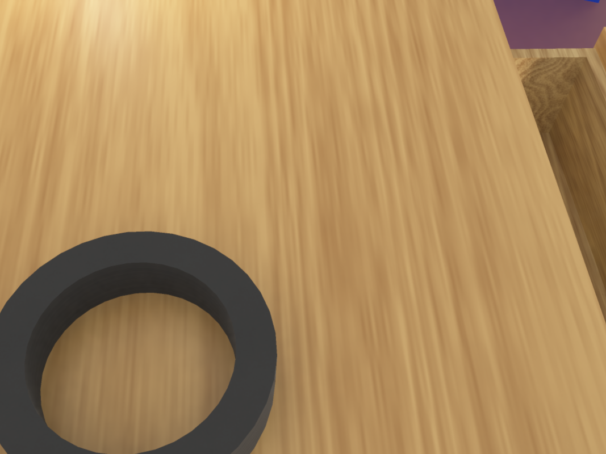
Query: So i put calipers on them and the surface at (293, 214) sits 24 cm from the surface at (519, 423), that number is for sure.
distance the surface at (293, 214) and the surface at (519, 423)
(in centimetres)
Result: 24 cm
